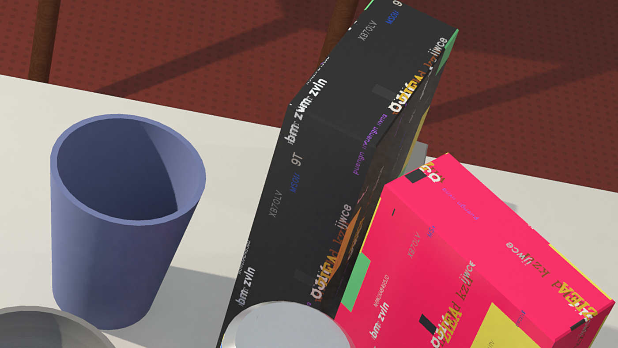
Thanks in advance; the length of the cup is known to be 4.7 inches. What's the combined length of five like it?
23.5 inches.
